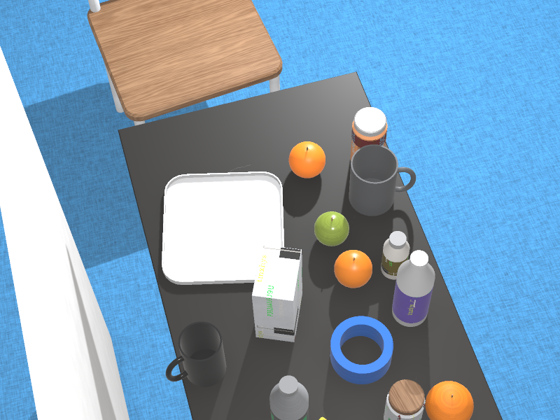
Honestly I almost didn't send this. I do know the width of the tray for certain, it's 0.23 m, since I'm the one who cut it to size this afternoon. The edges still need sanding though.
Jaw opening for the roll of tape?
0.11 m
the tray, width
0.23 m
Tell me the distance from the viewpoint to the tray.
2.04 m
